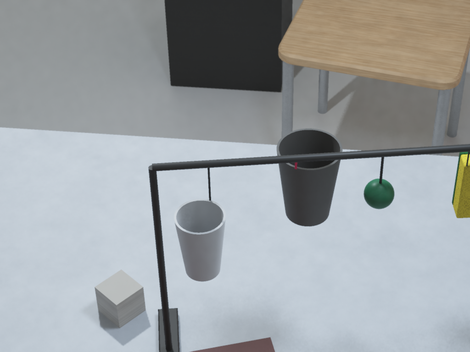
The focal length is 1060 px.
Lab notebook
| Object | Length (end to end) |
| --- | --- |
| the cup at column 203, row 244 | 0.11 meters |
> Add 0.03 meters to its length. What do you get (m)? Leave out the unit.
0.14
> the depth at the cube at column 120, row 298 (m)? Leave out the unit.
1.59
